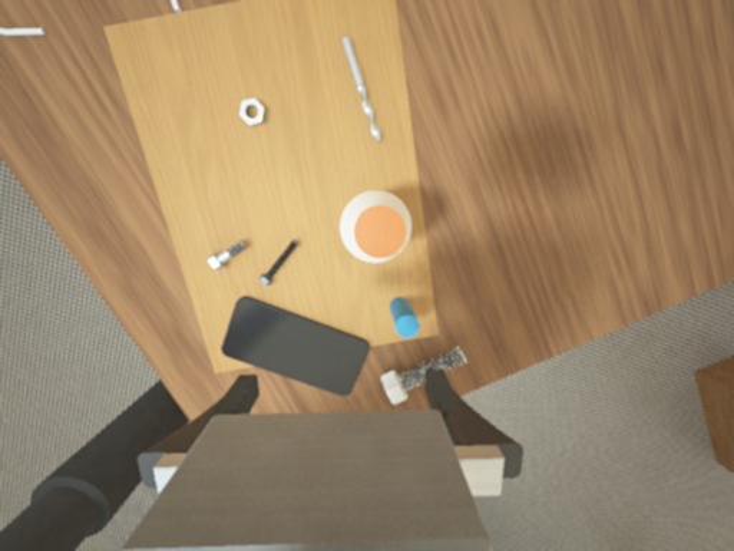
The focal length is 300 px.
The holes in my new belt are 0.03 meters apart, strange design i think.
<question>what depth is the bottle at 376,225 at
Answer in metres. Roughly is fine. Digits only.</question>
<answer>0.17</answer>
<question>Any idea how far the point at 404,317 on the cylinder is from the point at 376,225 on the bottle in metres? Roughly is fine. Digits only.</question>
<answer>0.12</answer>
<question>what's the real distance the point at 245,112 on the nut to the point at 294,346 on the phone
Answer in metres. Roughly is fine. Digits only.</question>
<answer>0.23</answer>
